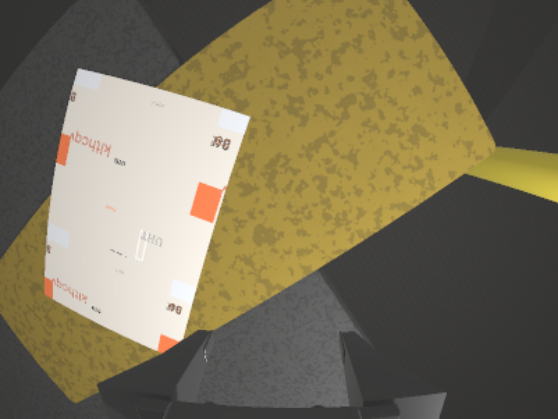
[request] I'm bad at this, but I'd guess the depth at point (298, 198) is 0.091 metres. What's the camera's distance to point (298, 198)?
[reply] approx. 0.328 metres
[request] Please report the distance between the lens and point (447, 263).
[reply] approx. 1.172 metres
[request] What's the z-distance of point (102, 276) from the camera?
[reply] approx. 0.367 metres
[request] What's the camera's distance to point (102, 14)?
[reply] approx. 0.303 metres
